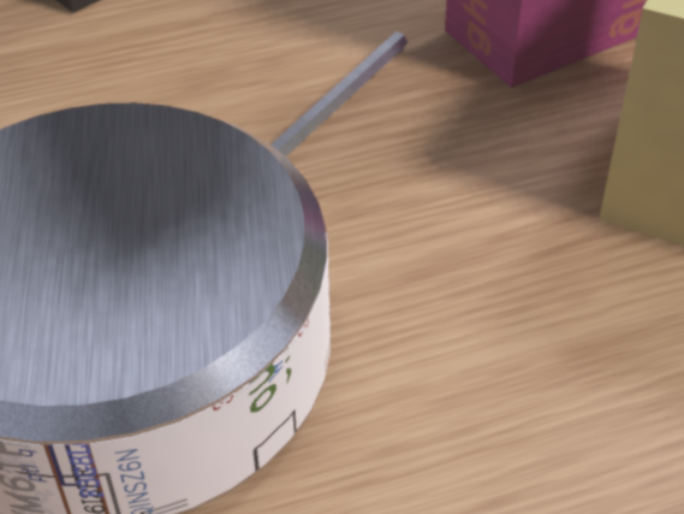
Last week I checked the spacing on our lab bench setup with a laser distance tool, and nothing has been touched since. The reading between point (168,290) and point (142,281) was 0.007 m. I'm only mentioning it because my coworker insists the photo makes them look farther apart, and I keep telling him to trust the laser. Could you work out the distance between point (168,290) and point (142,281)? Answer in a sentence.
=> I get 0.007 m.
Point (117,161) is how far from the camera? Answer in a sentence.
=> It's 0.284 m away.
